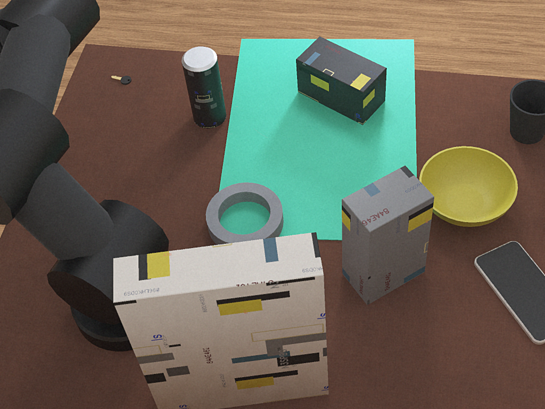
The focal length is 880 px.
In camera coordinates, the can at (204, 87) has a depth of 131 cm.
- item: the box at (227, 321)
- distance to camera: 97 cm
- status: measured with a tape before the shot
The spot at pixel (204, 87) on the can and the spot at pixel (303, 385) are 50 cm apart.
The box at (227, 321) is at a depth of 97 cm.
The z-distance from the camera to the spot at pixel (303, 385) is 112 cm.
